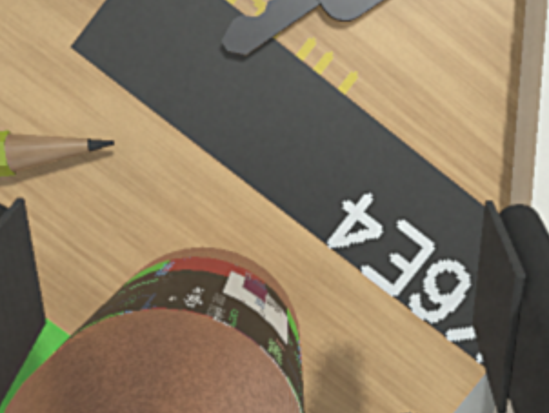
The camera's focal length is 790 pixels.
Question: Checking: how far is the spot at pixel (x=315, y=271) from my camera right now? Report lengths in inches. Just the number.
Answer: 7.6

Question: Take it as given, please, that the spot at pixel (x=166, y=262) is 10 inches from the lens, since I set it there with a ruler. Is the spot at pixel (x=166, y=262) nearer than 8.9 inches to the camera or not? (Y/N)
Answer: N

